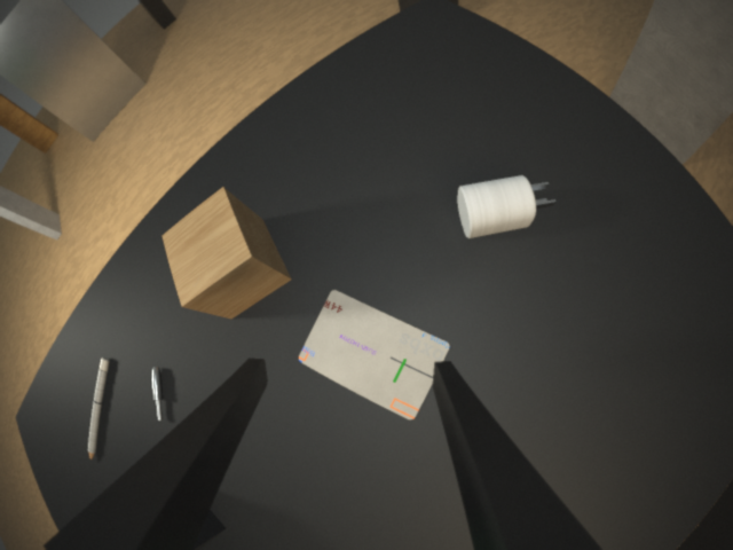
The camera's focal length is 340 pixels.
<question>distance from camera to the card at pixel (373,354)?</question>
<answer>Around 211 mm.</answer>
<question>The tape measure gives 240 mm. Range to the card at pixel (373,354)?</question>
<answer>It's 240 mm, as stated.</answer>
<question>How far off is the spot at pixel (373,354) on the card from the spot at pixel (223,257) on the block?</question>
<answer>125 mm</answer>
